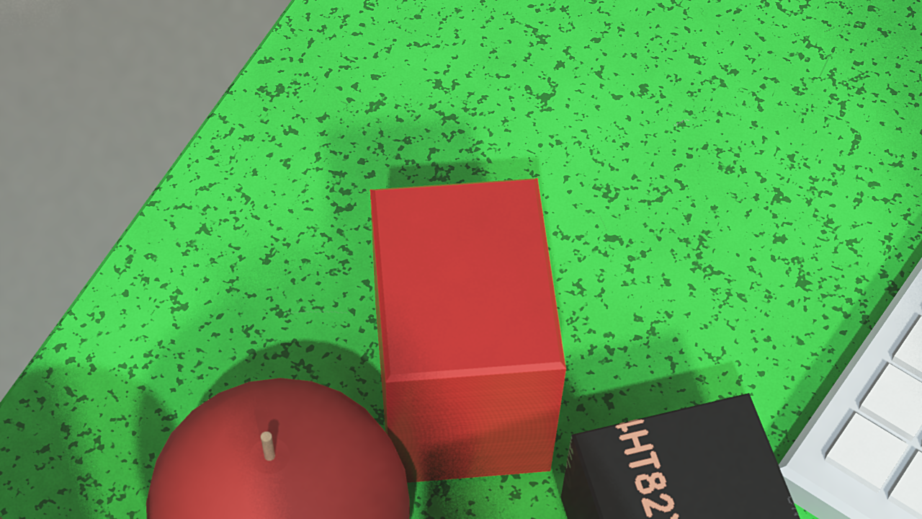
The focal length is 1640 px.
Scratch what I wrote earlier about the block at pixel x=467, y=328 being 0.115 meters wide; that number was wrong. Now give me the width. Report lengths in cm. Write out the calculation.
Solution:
Distance: about 40.4 cm
Opposite edges: (378, 336), (558, 322)
Apparent size = sqrt((558 - 378)^2 + (336 - 322)^2) = 181 px
Actual size = distance * apparent size / focal length = 40.4 * 181 / 1640 = 4.5 cm
